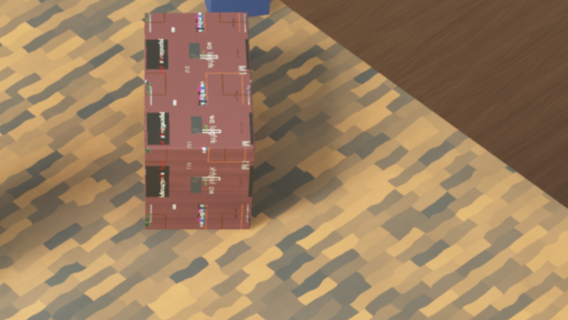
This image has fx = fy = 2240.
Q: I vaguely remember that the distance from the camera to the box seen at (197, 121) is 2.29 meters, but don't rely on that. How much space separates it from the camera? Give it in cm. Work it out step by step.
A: True size ≈ 6.7 cm
Edge pixels: (144, 120), (253, 120)
Size in pixels = 253 − 144 = 109 px
Distance = focal length × true size ÷ size in pixels = 2240 × 6.7 ÷ 109 = 137.7 cm
